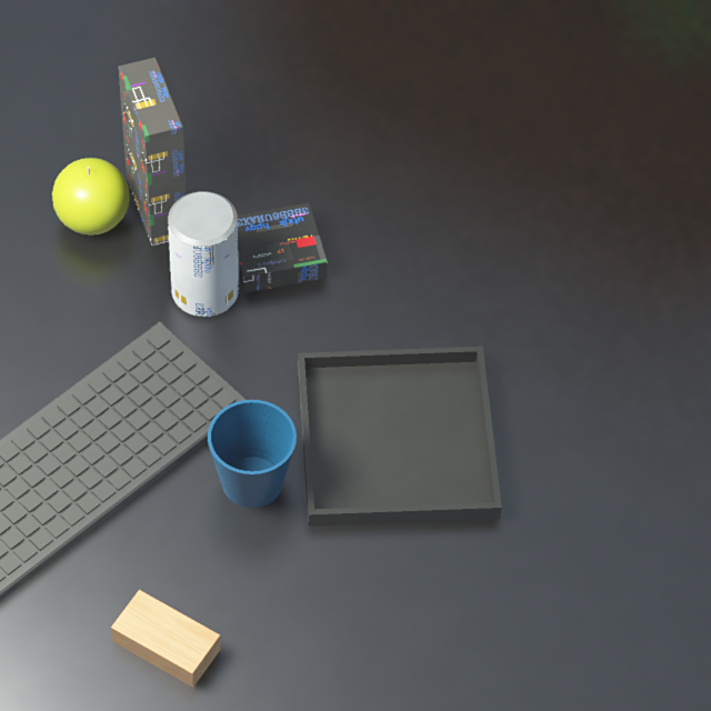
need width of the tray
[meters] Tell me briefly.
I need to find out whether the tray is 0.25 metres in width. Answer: I'd say 0.18 metres.
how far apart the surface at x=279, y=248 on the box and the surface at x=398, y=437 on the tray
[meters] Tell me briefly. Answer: Roughly 0.24 metres in a straight line.
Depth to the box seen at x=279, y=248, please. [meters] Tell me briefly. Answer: Its depth is about 2.44 metres.
